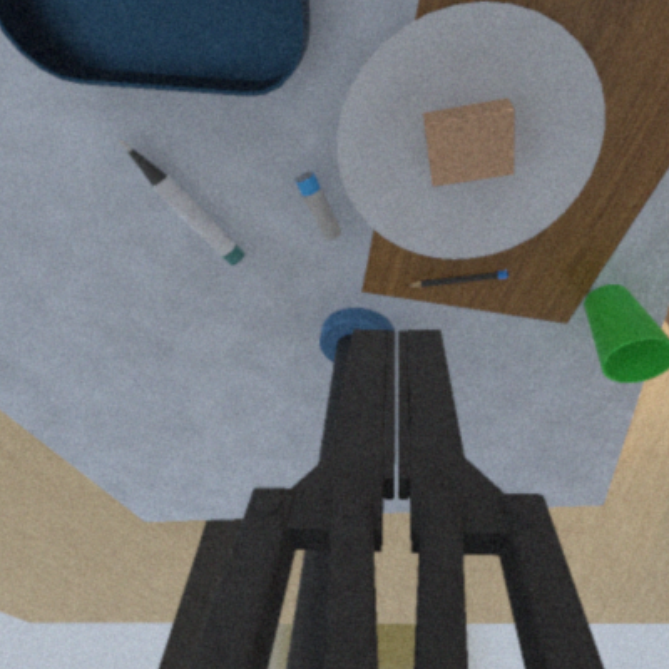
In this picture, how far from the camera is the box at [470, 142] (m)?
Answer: I'd estimate 0.308 m.
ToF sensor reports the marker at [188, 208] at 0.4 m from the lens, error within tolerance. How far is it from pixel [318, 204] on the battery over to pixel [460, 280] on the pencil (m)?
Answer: It comes to 0.166 m.
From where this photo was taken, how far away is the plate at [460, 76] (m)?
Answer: It's 0.293 m away.
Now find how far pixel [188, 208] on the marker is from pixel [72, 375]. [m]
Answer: I get 0.375 m.
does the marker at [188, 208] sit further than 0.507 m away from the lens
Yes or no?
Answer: No
